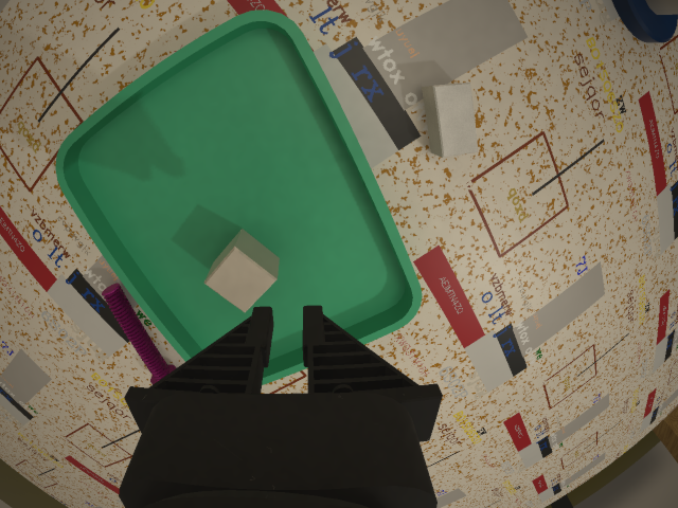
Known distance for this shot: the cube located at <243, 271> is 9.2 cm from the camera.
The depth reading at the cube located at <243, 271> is 9.2 cm.
